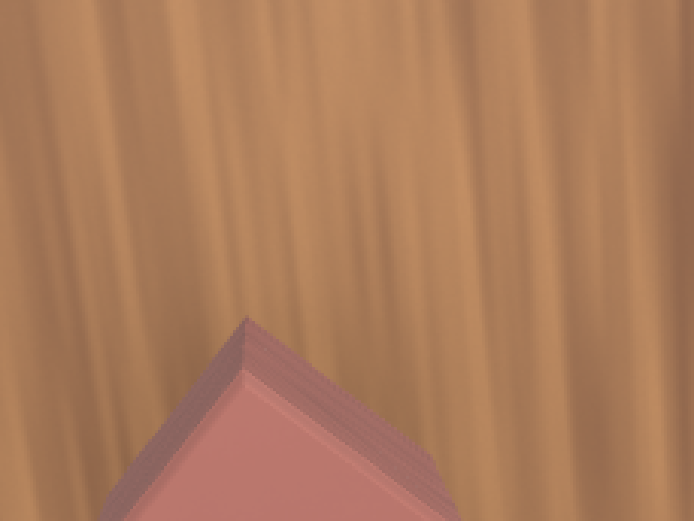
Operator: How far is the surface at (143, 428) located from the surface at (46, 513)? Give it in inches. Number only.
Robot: 0.8
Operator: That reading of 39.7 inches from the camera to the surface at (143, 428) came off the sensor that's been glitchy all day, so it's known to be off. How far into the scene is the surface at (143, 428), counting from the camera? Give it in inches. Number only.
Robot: 6.5
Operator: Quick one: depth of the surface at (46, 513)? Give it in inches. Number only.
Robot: 6.6
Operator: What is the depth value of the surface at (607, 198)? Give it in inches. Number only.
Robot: 6.5
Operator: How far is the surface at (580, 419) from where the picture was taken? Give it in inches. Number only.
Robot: 6.7
